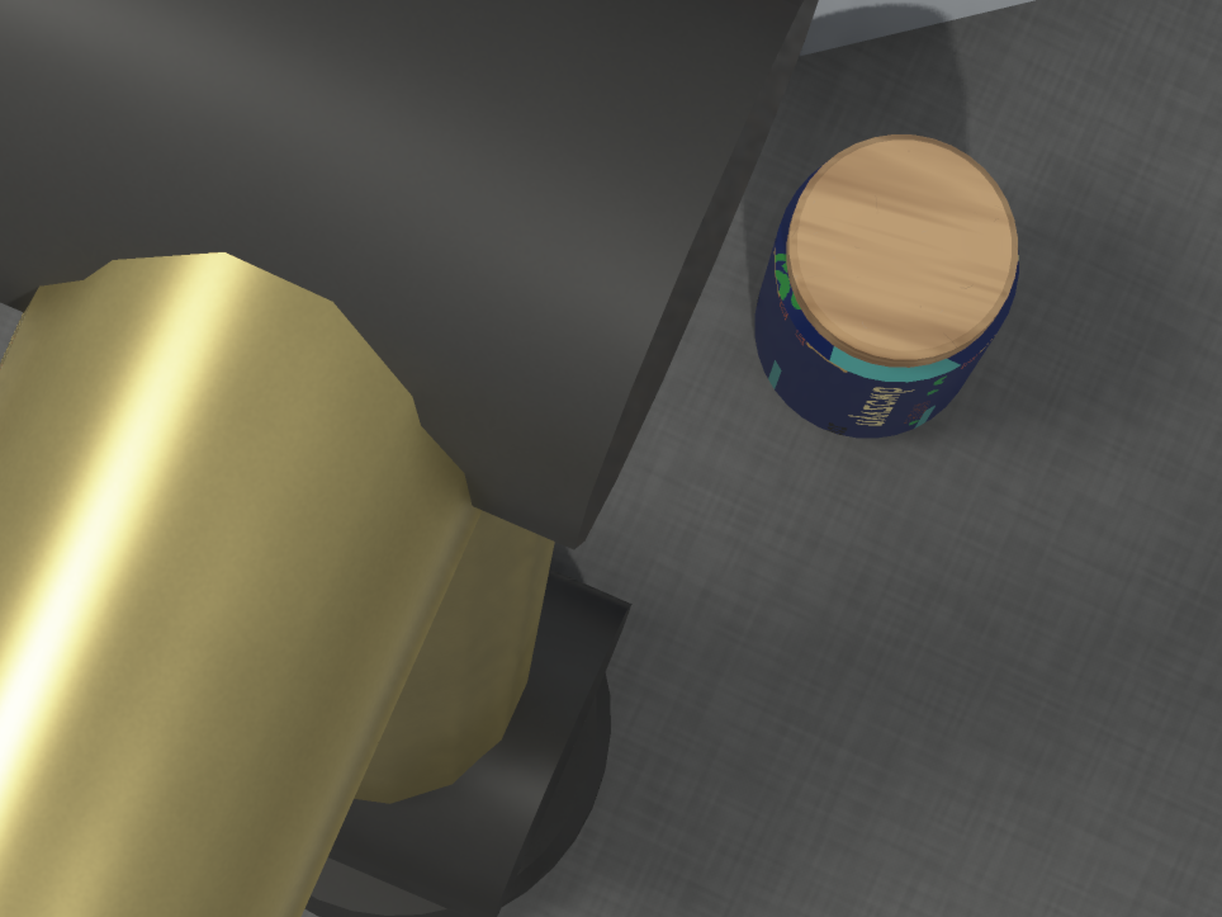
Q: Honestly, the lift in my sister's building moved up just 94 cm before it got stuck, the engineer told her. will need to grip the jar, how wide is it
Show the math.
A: Depth: about 94.6 cm
Endpoints: (780, 223), (986, 347)
Size in the image = sqrt((986 - 780)^2 + (347 - 223)^2) = 240 px
Focal length: about 3550 px
Actual size = depth * size in the image / focal length = 94.6 * 240 / 3550 = 6.4 cm
